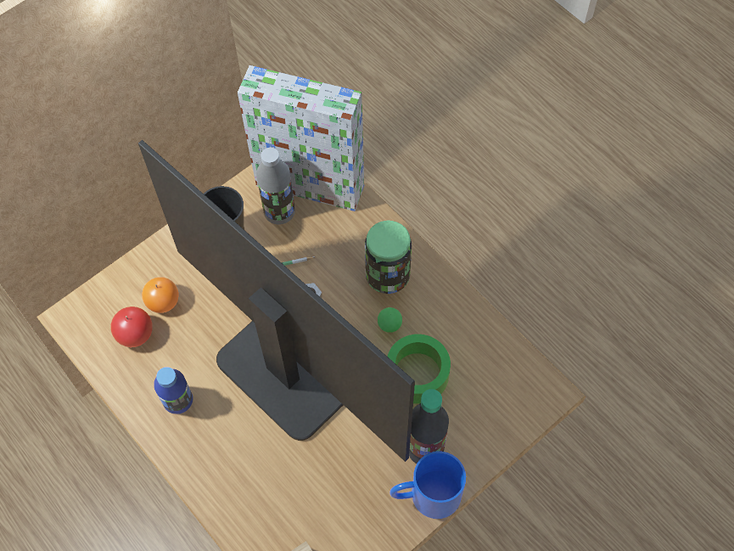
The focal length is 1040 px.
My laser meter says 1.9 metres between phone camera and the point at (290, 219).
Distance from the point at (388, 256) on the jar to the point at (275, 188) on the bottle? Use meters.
Roughly 0.24 metres
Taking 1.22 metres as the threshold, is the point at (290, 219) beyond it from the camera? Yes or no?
Yes
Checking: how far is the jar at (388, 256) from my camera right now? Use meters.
Roughly 1.71 metres
